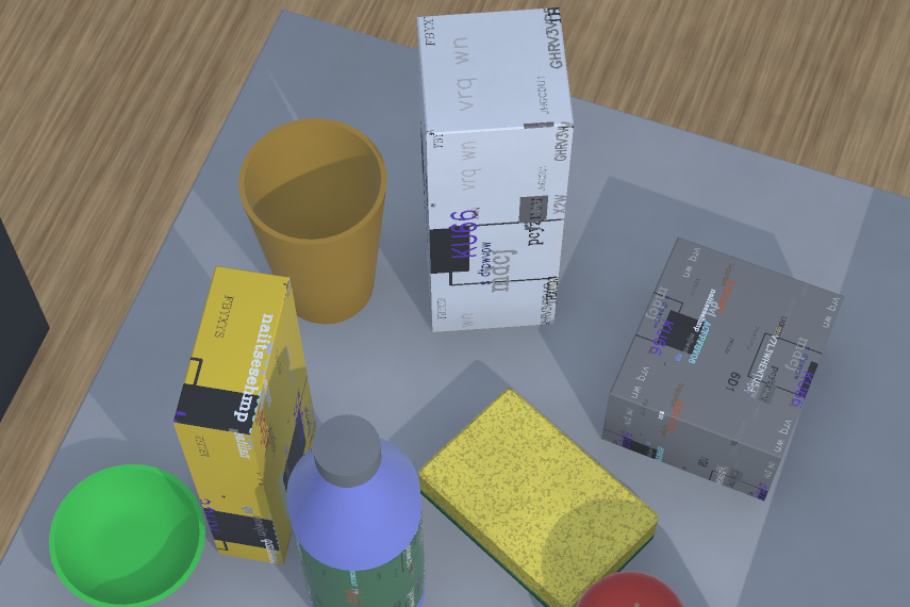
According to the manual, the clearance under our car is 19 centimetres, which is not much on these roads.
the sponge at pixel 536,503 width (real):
7.6 centimetres
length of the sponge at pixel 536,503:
11.2 centimetres
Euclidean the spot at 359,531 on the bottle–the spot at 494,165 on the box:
19.3 centimetres
